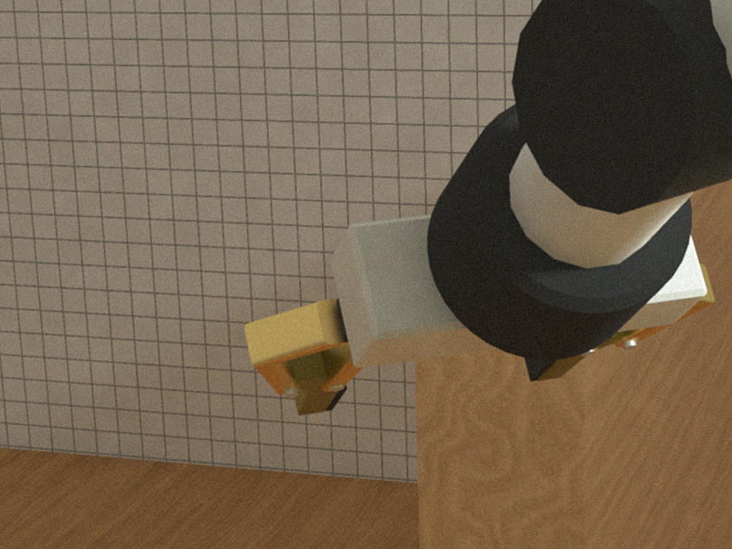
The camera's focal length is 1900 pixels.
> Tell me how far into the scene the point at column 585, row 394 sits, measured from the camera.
51.8 in
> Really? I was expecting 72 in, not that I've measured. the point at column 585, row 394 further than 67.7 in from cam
No
